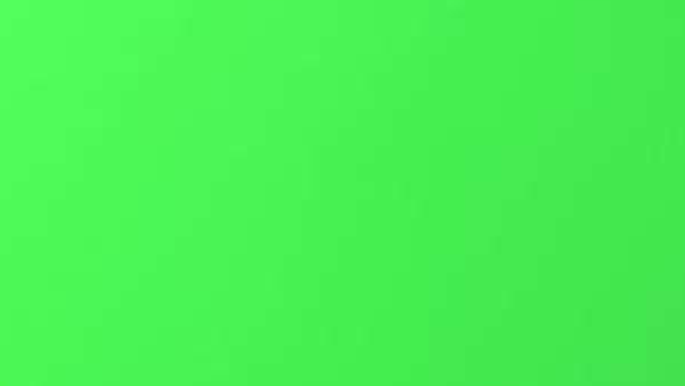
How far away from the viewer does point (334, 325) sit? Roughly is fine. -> 20 cm, roughly.
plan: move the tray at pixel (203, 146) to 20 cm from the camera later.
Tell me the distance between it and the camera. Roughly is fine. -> Somewhere near 19 cm.
